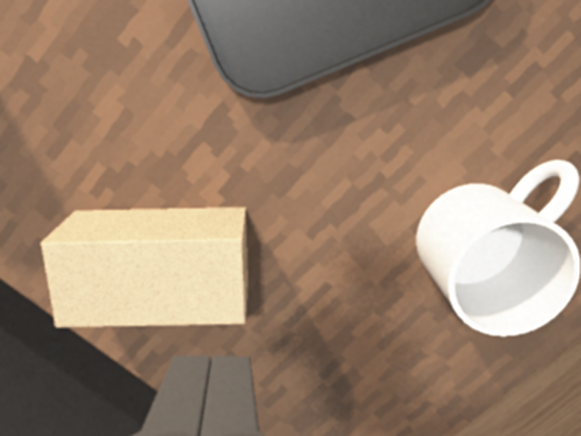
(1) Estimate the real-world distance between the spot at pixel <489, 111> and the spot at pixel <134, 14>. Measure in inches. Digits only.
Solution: 10.1
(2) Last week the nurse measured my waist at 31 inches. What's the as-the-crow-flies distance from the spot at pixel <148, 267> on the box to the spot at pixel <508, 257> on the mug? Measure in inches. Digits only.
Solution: 10.8
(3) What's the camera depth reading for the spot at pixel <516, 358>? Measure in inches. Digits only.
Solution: 19
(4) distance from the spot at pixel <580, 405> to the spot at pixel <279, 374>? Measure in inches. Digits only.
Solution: 40.4
